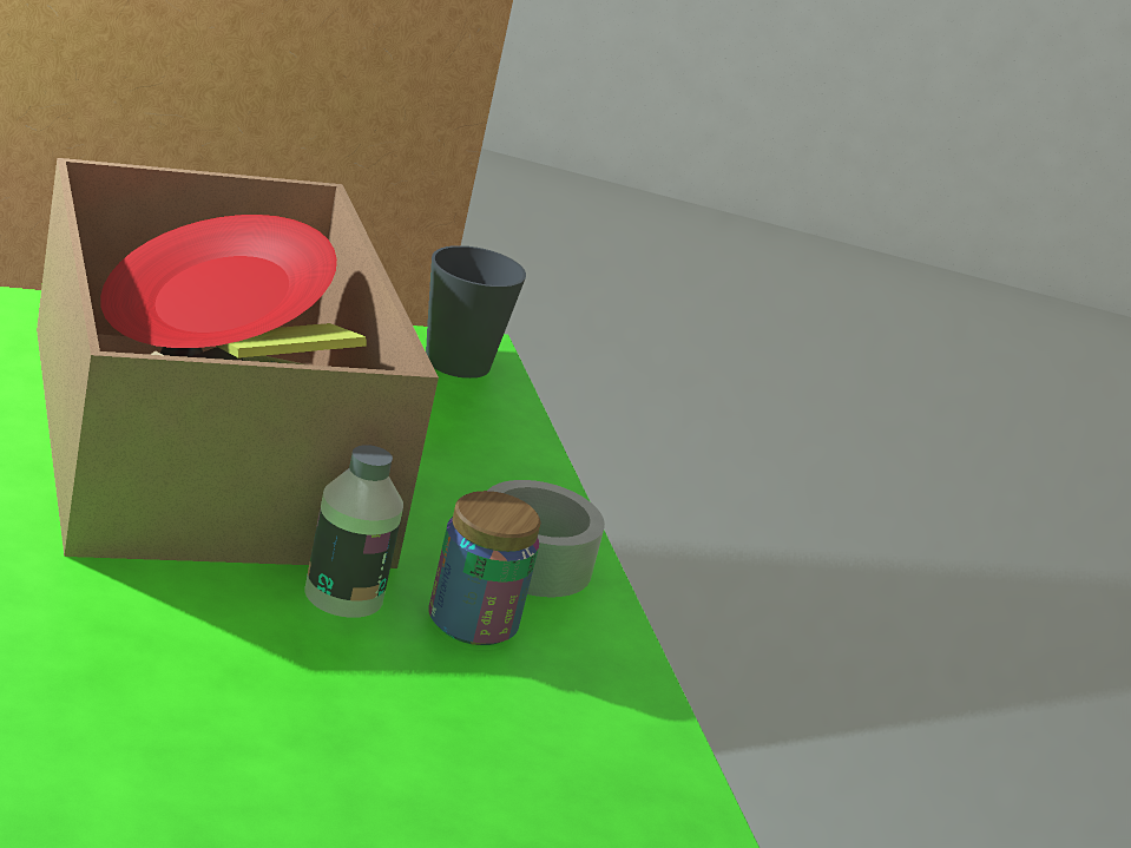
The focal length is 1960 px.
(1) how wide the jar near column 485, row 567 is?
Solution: 0.07m.
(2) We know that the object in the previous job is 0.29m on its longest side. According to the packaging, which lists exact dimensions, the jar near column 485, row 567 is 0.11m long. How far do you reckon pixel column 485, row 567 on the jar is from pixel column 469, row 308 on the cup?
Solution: 0.43m.
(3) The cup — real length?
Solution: 0.13m.
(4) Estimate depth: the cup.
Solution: 1.78m.
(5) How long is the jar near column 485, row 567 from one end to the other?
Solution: 0.11m.
